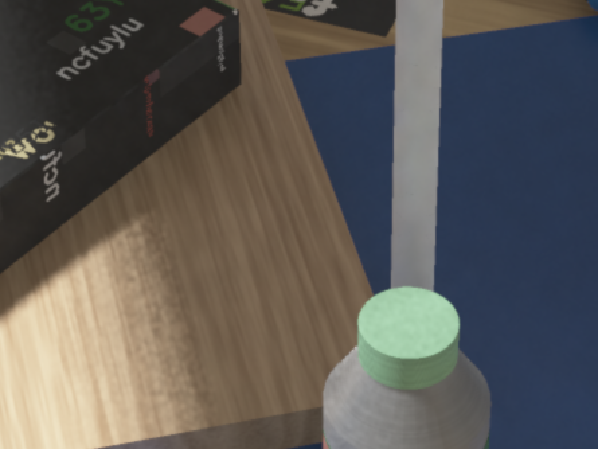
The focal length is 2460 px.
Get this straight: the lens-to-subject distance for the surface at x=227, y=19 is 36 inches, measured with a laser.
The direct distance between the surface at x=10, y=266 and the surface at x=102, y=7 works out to 4 inches.
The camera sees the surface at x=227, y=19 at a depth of 36 inches.
